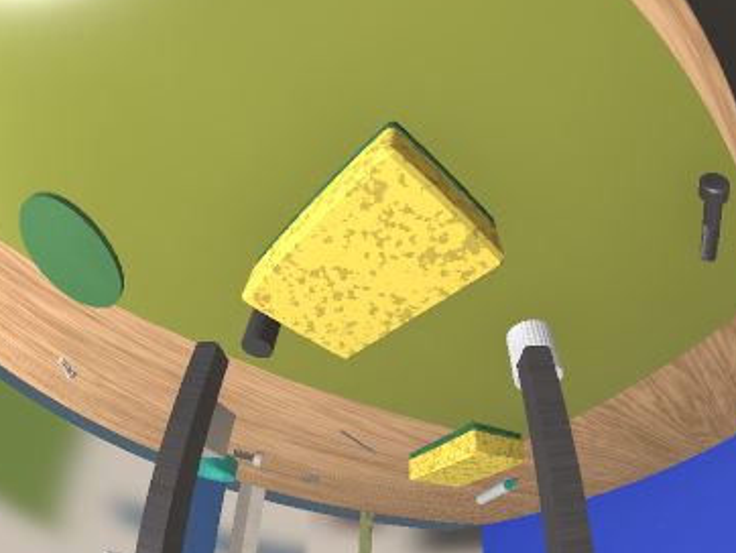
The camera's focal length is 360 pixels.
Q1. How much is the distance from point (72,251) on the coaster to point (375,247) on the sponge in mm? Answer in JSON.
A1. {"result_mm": 192}

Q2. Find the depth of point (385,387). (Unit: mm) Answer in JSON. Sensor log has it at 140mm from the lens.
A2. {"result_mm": 140}

